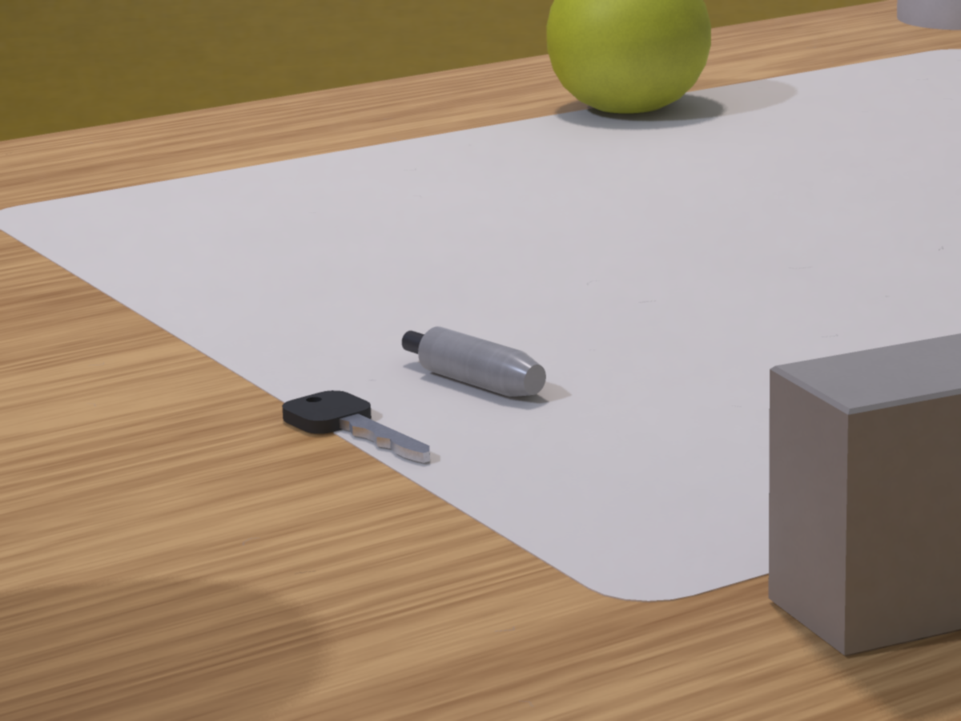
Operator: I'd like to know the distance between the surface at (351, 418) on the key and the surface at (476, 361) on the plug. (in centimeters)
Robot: 3.9
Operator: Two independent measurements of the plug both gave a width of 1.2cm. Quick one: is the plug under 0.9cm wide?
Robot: no
